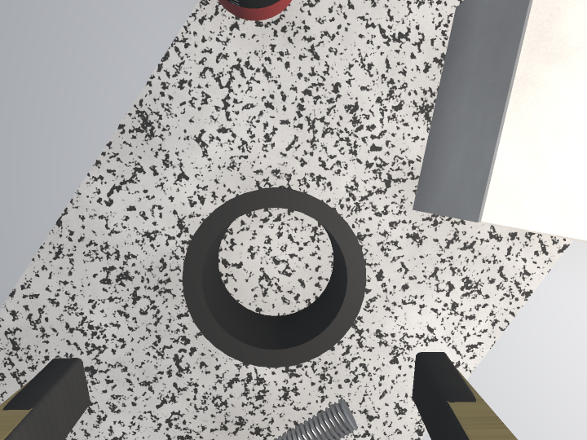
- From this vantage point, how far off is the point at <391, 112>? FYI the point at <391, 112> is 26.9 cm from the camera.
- 26.9 cm.
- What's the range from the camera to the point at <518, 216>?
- The depth is 18.4 cm.
